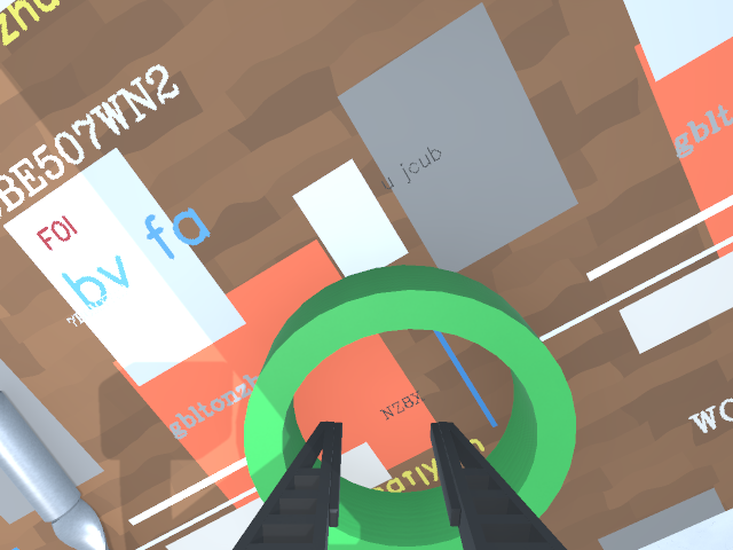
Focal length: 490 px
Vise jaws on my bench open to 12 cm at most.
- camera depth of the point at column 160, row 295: 15.6 cm.
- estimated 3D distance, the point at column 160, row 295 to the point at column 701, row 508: 20.9 cm.
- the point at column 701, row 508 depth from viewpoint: 18.1 cm.
